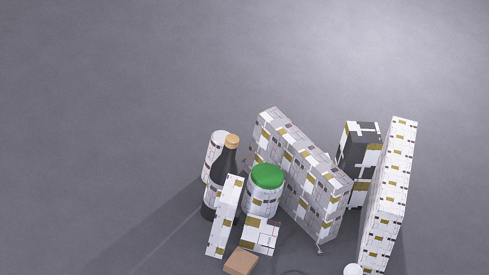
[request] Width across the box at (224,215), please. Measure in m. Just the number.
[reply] 0.04
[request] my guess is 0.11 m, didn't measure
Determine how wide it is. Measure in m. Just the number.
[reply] 0.04
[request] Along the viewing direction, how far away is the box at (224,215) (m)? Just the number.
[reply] 3.87
